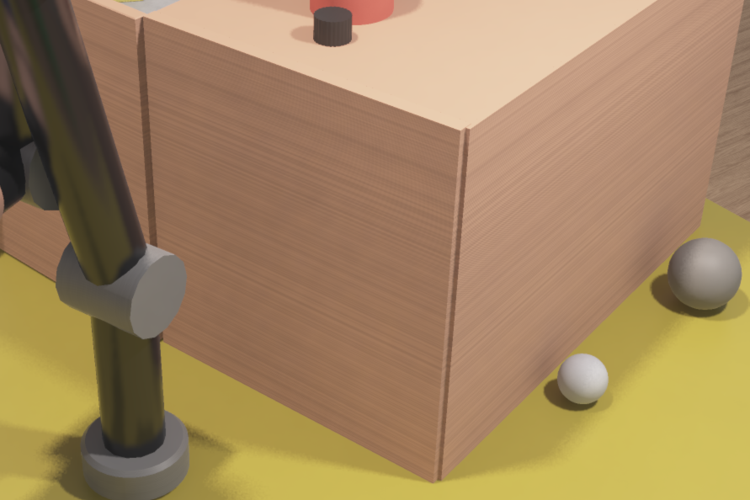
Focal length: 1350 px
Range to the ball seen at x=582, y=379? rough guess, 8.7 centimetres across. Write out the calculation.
Physical size: about 4.4 cm
Endpoints: (565, 360), (600, 396)
Size in pixels = sqrt((600 - 565)^2 + (396 - 360)^2) = 50 px
Depth = focal length * physical size / size in pixels = 1350 * 4.4 / 50 = 118.8 cm
